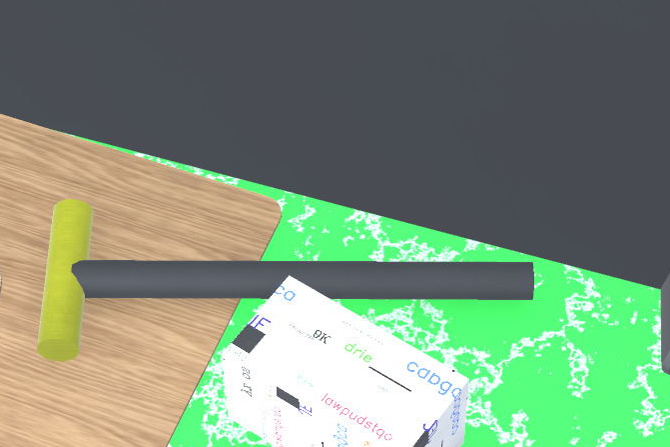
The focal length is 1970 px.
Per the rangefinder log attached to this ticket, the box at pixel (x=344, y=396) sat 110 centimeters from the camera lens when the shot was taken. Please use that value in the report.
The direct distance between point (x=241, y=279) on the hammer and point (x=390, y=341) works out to 12.7 centimeters.
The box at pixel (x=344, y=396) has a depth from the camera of 110 centimeters.
